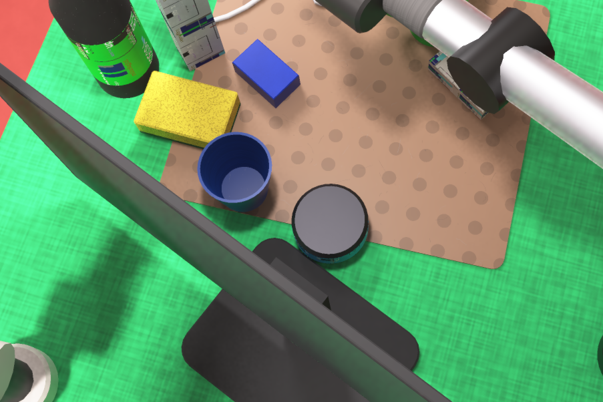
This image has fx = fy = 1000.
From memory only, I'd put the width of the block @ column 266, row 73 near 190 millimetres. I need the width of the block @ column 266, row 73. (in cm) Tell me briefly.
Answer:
I'd put it at 4.6 centimetres.
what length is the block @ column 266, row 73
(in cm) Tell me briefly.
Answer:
It's about 7.5 centimetres long.
